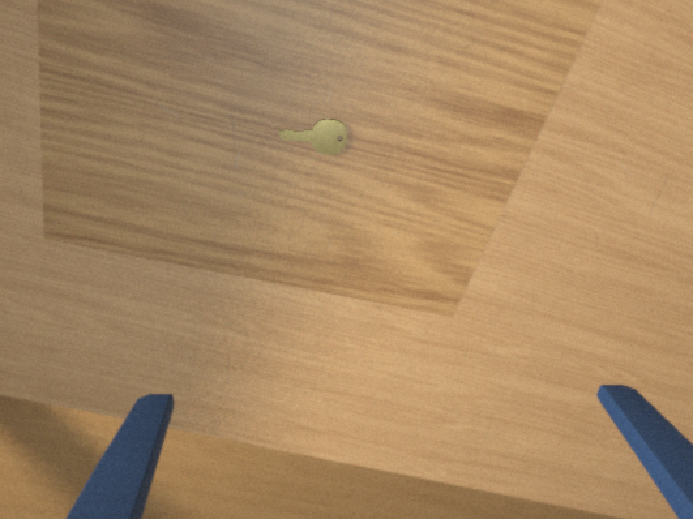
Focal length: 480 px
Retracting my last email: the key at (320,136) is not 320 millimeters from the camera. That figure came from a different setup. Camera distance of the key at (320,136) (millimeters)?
~326 millimeters
